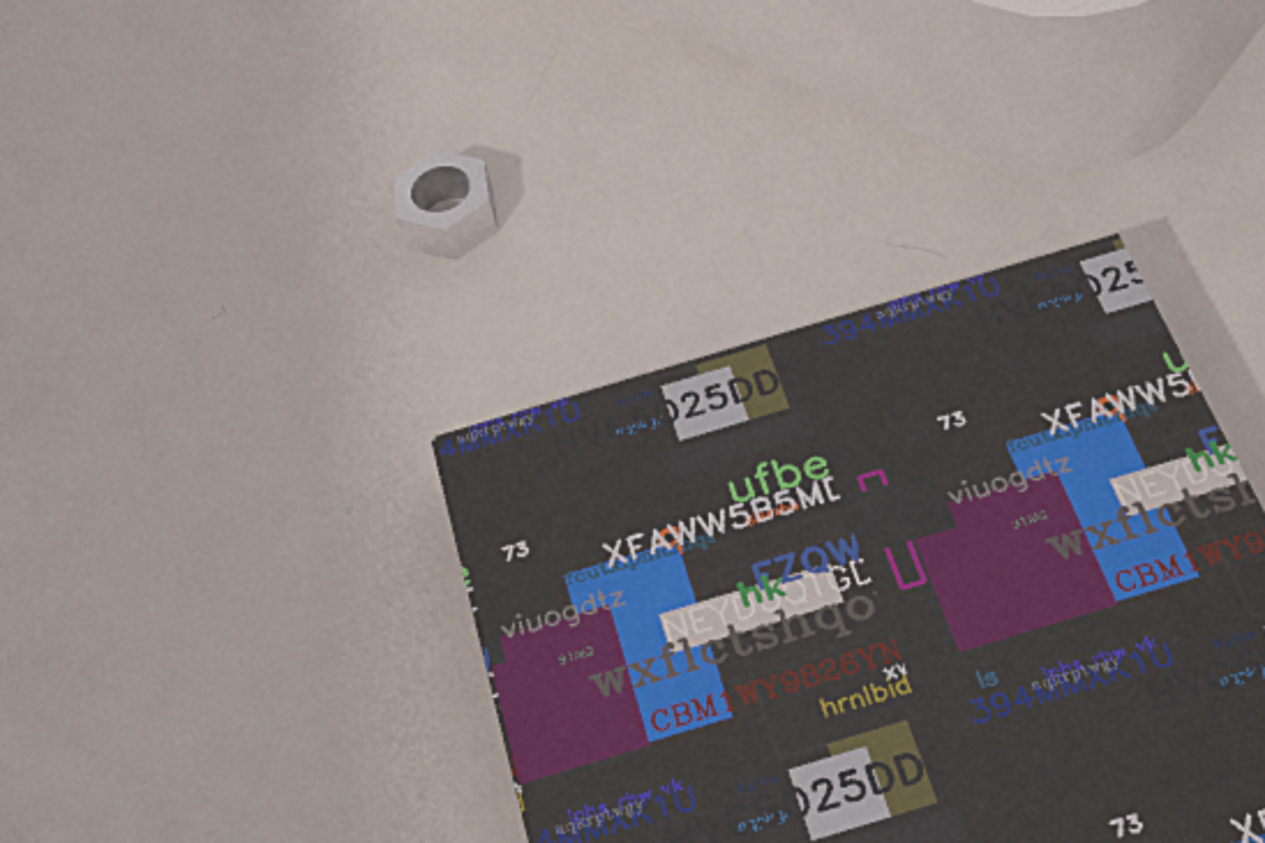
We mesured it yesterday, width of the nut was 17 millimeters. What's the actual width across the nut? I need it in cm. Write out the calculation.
Physical size: about 1.7 cm, as given
So the width is 1.7 cm.
